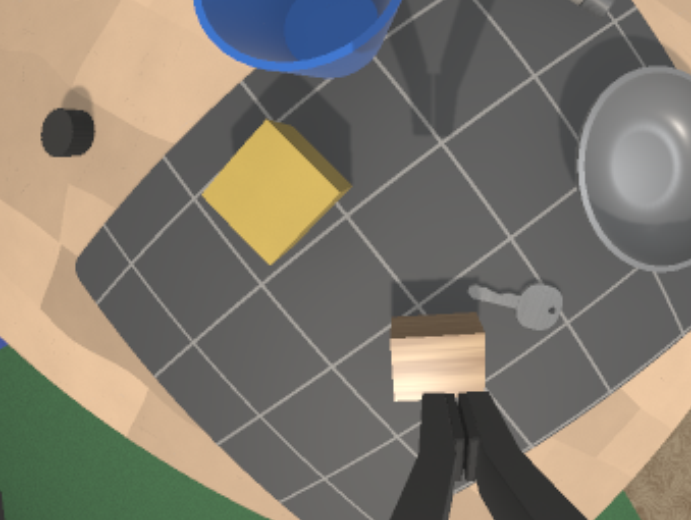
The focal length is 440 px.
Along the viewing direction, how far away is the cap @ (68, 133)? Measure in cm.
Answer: 20.6
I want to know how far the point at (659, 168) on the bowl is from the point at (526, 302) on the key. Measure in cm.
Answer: 10.2
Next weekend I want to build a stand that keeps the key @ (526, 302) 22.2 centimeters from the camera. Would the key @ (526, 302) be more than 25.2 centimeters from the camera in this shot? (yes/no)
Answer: No.
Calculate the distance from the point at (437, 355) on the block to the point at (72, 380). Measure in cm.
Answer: 25.4
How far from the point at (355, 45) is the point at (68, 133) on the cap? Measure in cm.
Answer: 17.7
